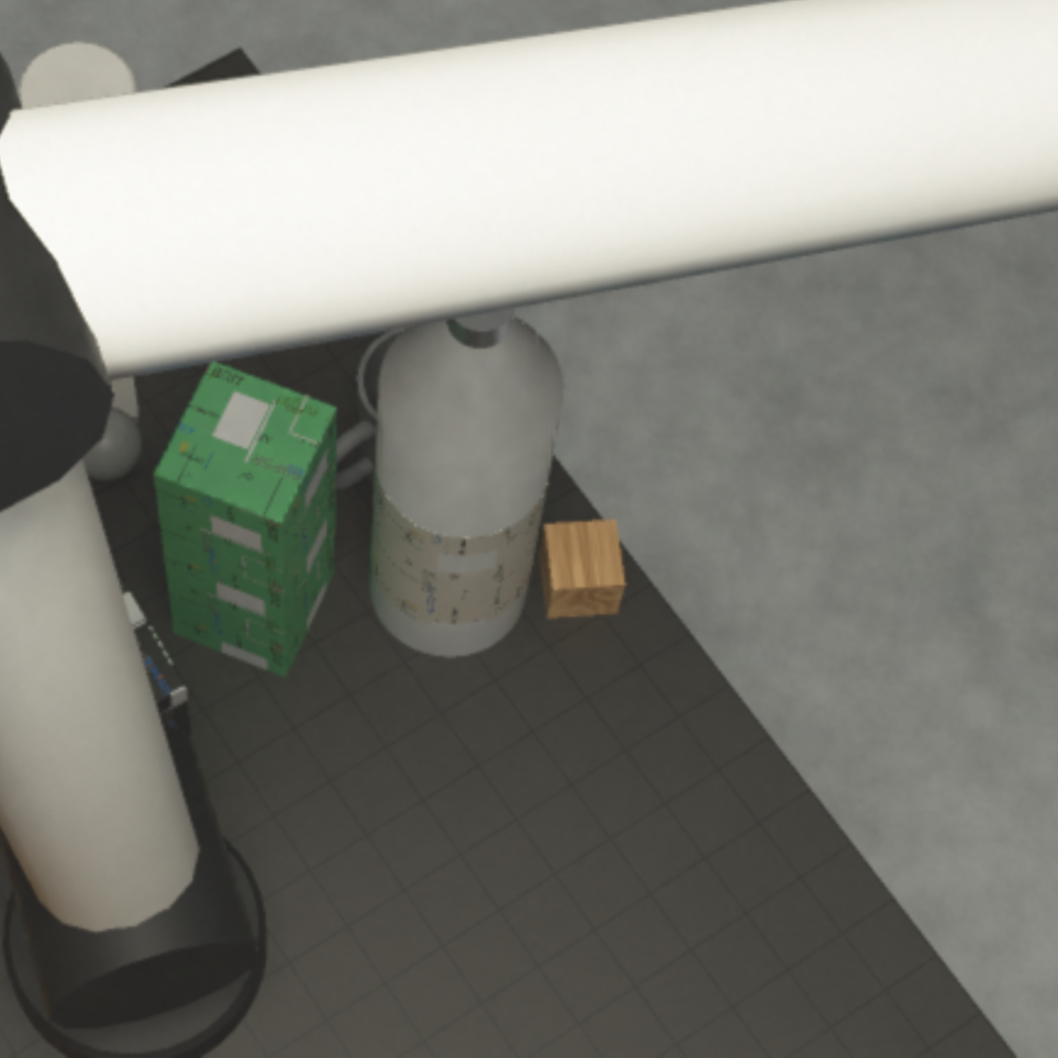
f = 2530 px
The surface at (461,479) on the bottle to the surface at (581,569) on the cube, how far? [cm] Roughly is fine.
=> 20 centimeters.
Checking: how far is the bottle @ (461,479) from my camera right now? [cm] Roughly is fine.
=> 119 centimeters.
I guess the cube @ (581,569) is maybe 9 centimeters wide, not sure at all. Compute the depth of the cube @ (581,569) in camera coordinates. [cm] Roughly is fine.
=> 137 centimeters.
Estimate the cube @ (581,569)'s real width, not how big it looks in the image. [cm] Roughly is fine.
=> 4 centimeters.
